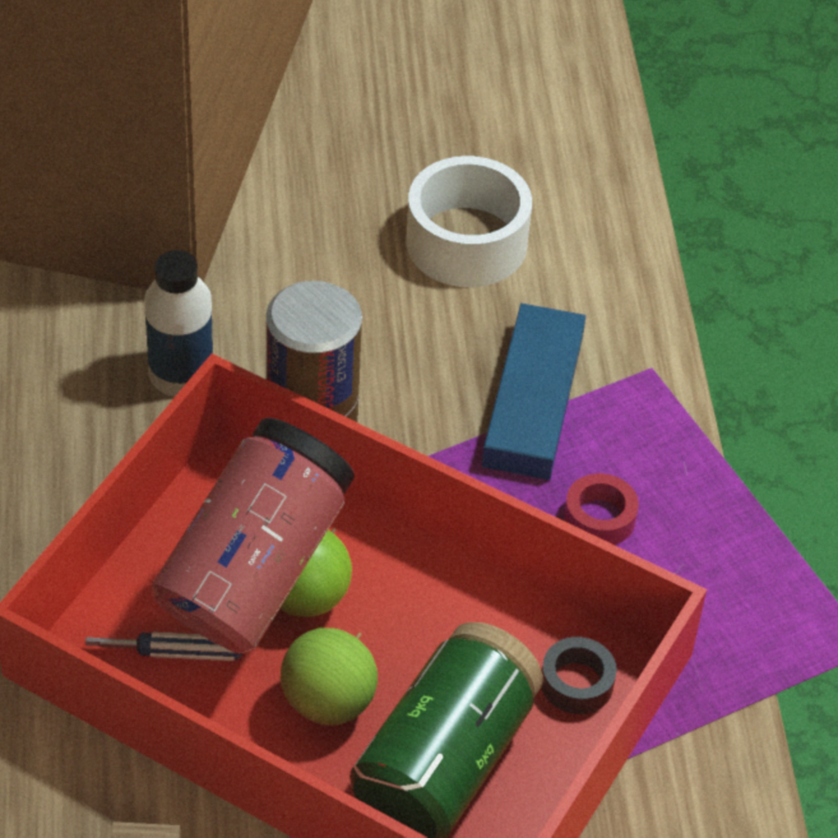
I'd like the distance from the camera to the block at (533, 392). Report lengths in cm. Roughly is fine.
175 cm
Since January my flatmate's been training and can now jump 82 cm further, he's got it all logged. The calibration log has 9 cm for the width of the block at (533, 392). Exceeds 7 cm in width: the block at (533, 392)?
Yes
